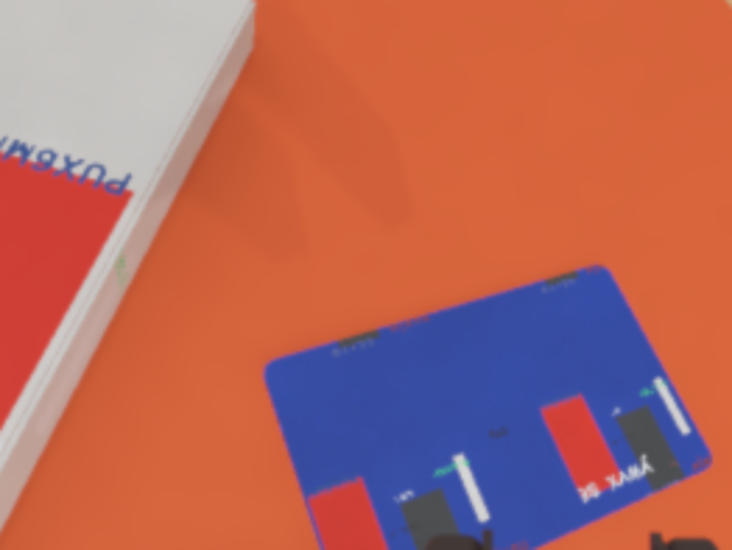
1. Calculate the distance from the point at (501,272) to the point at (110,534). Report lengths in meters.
0.096 metres
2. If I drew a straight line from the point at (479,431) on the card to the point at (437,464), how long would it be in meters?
0.012 metres
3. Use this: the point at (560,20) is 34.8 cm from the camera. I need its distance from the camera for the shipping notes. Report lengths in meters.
0.348 metres
